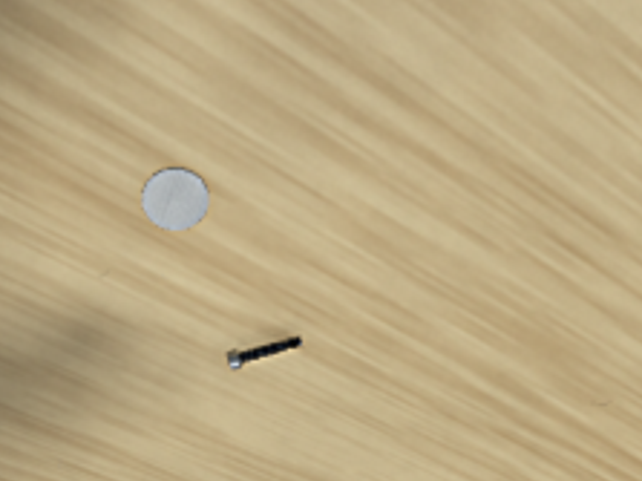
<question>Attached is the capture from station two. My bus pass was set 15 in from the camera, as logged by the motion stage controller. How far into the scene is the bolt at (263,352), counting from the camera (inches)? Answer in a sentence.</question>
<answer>The distance from the camera to the bolt at (263,352) is 9 in.</answer>
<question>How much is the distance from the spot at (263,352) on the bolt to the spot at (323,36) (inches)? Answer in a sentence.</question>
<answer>Measured point to point, the spot at (263,352) on the bolt and the spot at (323,36) are 4 in apart.</answer>
